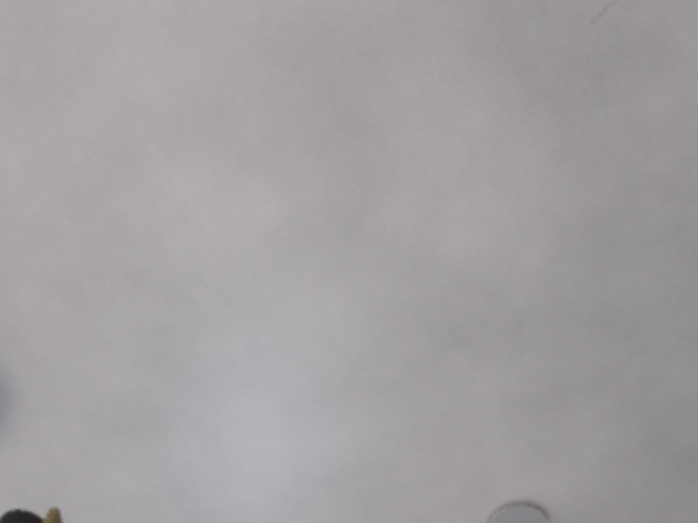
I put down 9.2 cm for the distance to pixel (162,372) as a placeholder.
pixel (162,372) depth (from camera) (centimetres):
23.1
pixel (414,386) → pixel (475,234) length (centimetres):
4.9
